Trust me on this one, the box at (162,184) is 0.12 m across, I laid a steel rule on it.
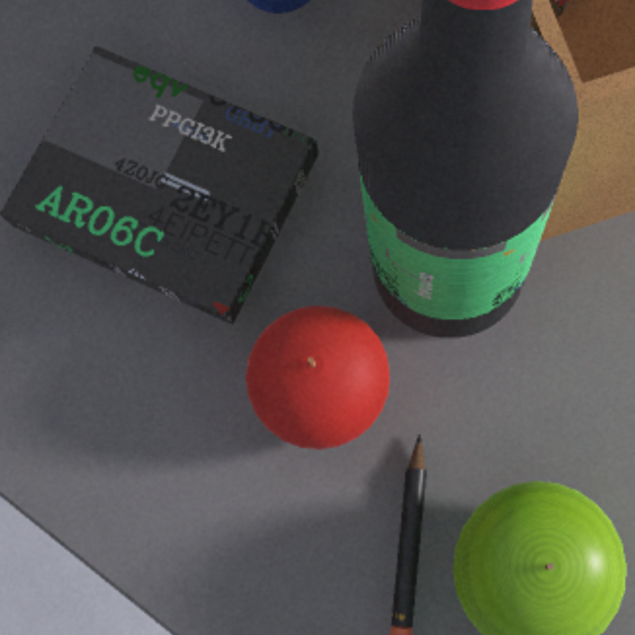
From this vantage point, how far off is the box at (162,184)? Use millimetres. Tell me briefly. 538 mm from the camera.
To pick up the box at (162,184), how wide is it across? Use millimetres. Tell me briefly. The stated value is 120 mm.
